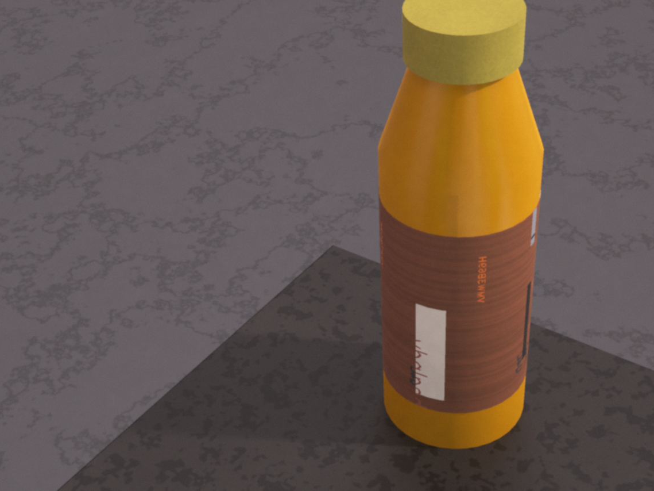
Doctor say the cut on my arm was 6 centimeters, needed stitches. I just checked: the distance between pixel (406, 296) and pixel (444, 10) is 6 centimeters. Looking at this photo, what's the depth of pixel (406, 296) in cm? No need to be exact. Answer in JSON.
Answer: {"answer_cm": 23}
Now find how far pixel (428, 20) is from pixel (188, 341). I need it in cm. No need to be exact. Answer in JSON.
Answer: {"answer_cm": 110}
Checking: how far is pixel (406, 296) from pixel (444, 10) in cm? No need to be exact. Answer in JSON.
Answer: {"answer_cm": 6}
